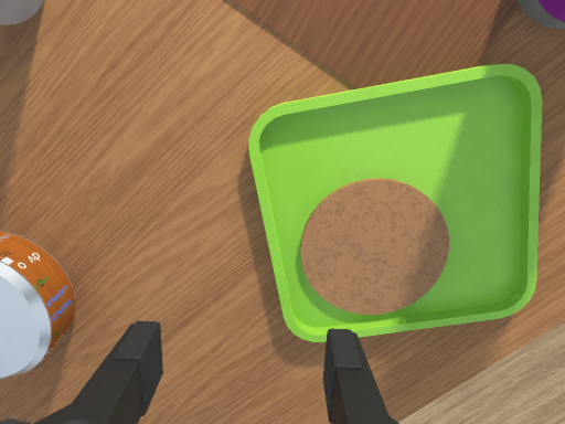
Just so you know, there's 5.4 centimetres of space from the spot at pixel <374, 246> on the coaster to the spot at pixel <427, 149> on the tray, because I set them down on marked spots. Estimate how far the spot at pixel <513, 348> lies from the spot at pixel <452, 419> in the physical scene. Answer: Straight line: 94.3 centimetres.
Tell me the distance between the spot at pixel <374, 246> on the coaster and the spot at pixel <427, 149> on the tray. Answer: It comes to 5.4 centimetres.
